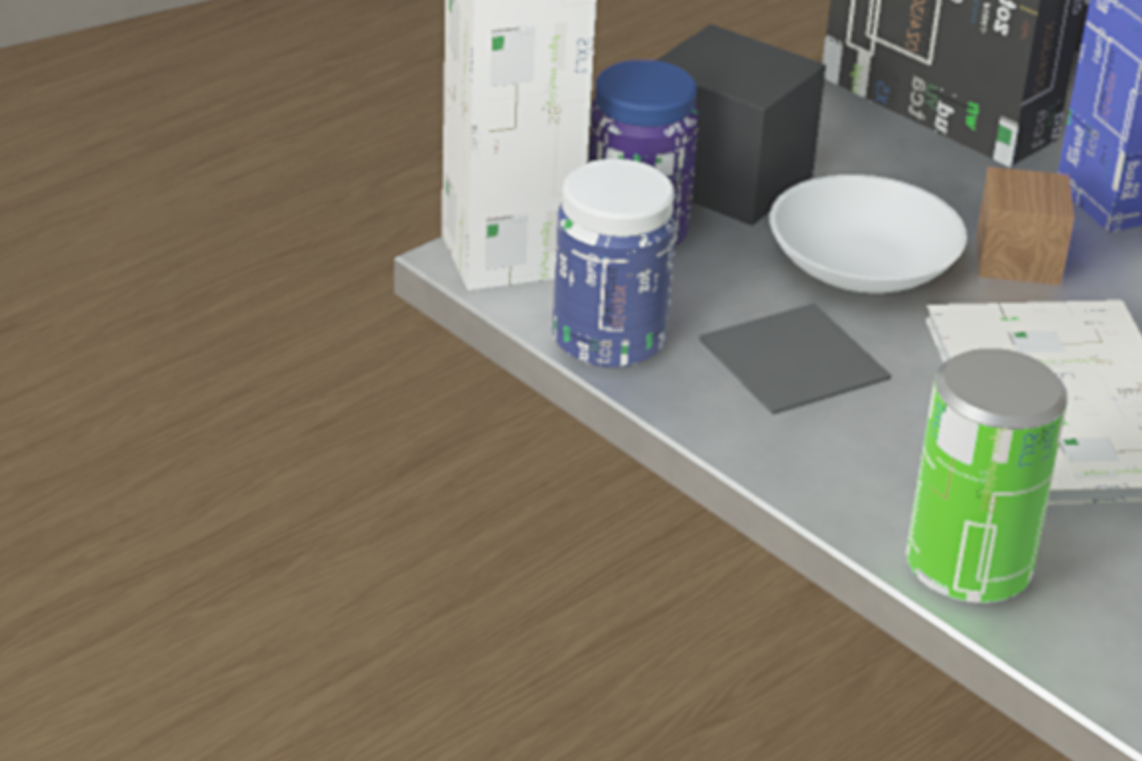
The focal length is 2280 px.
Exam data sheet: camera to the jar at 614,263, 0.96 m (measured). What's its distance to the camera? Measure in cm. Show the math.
Distance ≈ 96.0 cm (given)
Answer: 96.0 cm
